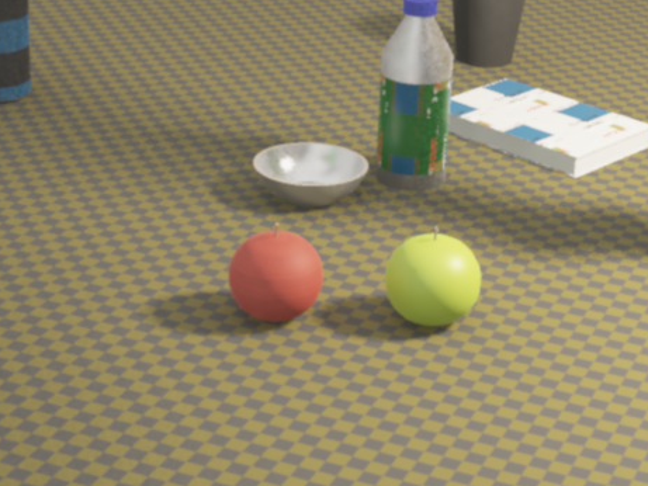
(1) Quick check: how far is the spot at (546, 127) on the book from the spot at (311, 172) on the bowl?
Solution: Approx. 0.25 m.
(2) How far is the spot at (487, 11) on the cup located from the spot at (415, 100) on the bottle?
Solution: Approx. 0.36 m.
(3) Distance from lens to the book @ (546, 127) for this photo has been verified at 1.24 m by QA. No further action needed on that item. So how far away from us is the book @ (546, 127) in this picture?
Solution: 1.24 m.
